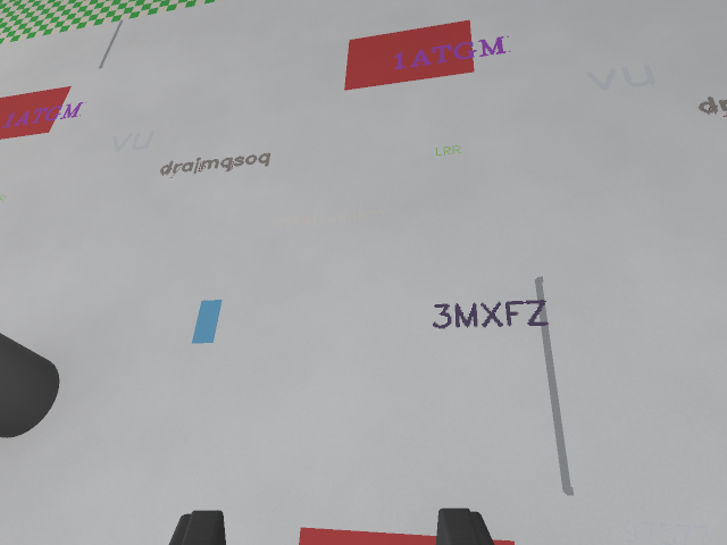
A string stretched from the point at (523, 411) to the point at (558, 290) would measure 0.044 metres.
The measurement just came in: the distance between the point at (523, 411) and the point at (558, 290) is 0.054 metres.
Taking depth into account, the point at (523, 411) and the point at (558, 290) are 0.054 metres apart.
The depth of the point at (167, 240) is 0.281 metres.
